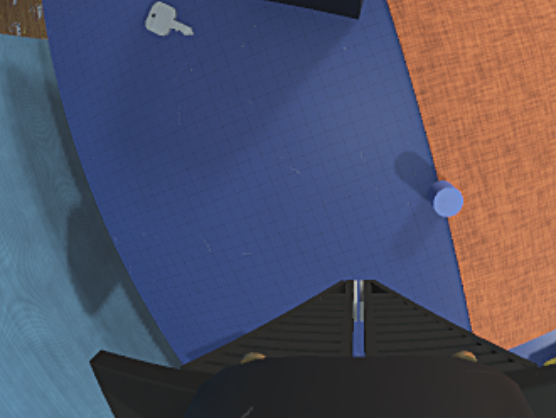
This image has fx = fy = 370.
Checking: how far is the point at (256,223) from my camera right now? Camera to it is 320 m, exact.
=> It looks closer to 318 mm, so I'd double-check that 320 m.
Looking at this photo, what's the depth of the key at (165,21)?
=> 277 mm.
